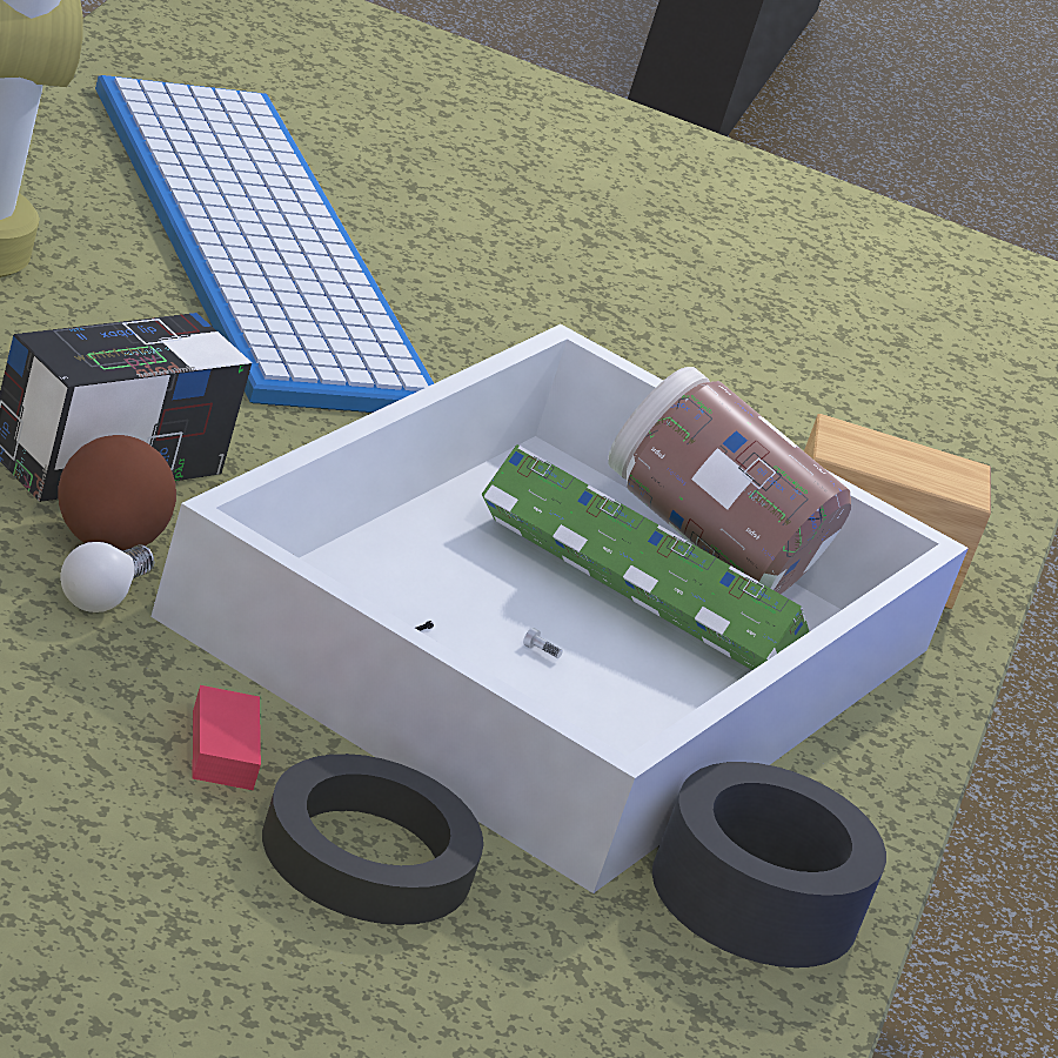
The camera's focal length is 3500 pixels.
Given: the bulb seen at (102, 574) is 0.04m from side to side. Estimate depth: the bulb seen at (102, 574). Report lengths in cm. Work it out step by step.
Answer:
True size = 4.0 cm (given)
Edges: (61, 577), (138, 577)
Size in pixels = 138 − 61 = 77 px
Depth = focal length × true size ÷ size in pixels = 3500 × 4.0 ÷ 77 = 181.8 cm
